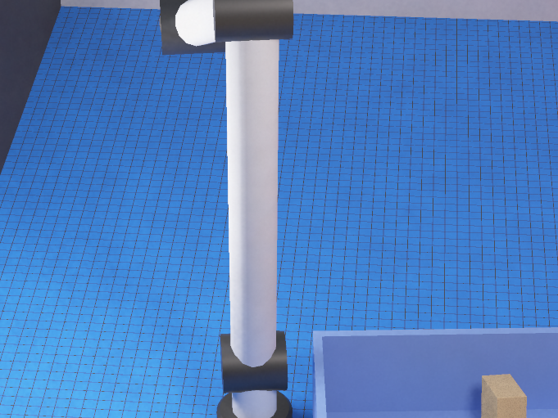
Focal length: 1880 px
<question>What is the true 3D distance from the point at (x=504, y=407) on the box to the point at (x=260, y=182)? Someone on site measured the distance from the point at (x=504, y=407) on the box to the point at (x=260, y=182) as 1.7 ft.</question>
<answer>1.7 ft</answer>
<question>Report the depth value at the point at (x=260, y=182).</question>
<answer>8.1 ft</answer>
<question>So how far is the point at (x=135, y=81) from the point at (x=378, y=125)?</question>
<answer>1.6 ft</answer>
